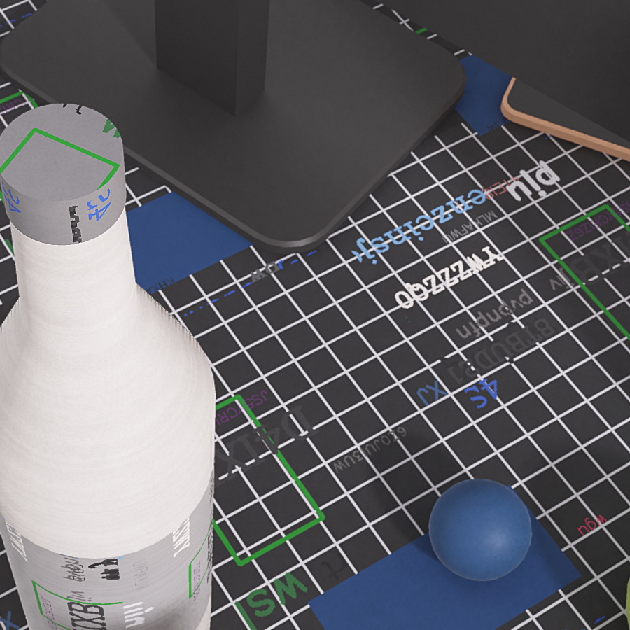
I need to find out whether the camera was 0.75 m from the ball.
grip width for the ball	0.041 m.
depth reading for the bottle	0.367 m.
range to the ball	0.544 m.
